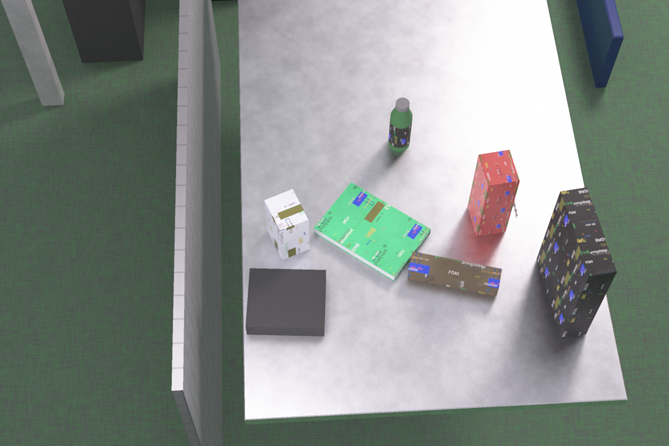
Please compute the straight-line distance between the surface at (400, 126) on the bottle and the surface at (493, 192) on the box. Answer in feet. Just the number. 1
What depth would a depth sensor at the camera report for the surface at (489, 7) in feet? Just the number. 8.6
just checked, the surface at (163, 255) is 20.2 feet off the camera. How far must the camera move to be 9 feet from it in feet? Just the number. 11.2
